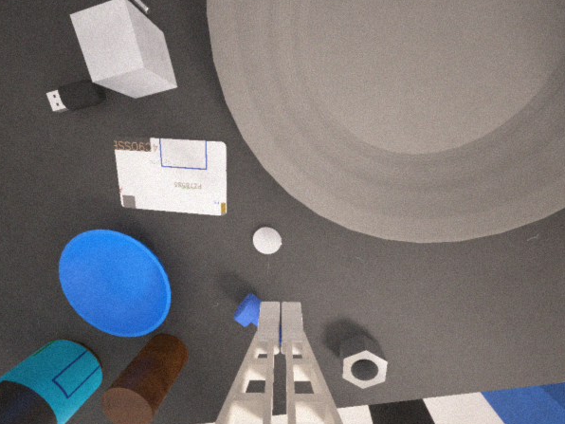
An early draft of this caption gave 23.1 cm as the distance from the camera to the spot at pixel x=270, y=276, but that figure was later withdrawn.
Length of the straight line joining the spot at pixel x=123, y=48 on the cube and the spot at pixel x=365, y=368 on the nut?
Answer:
27.3 cm.
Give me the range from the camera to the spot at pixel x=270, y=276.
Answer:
17.7 cm.
